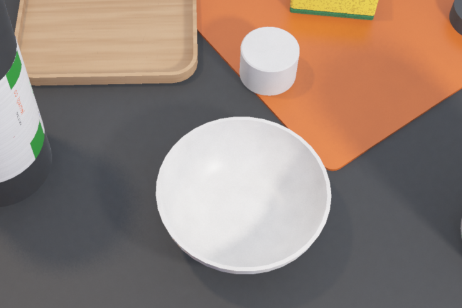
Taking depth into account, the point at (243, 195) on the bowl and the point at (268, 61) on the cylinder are 5 in apart.
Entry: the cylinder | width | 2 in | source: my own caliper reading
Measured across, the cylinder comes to 2 in.
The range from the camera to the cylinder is 26.5 in.
